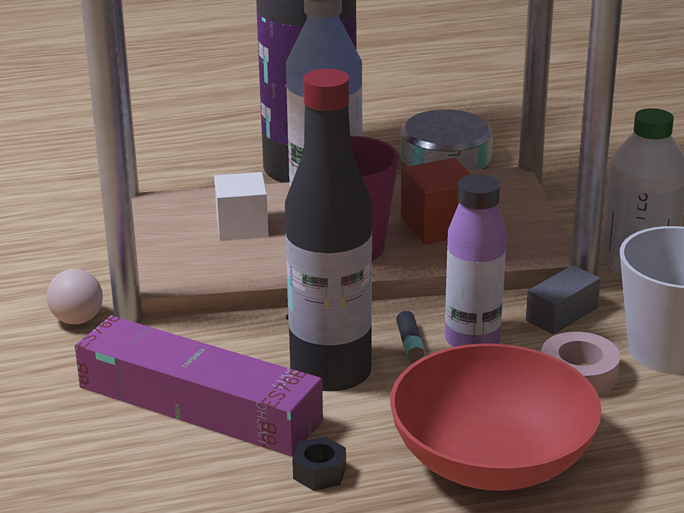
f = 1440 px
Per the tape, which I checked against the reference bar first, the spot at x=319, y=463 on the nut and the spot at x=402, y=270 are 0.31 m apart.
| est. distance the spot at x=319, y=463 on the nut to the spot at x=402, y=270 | 0.31 m |
